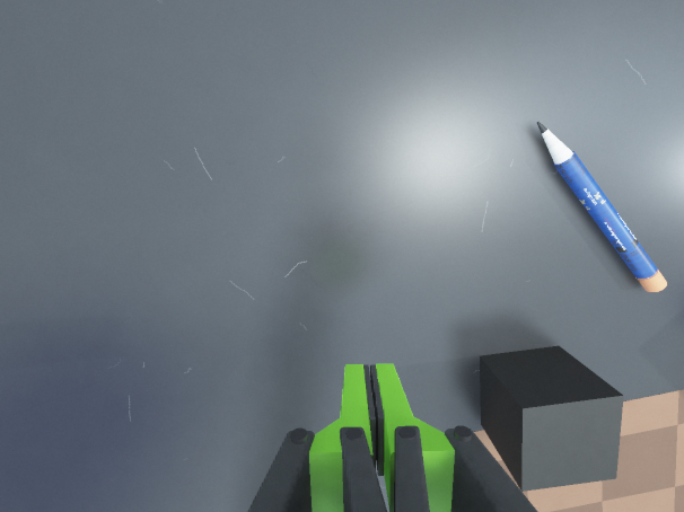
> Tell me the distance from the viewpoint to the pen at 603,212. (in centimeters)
19.7 cm
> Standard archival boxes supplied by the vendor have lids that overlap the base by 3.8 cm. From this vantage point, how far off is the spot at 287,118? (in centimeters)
18.7 cm
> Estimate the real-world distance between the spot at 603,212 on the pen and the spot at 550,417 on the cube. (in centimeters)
11.1 cm
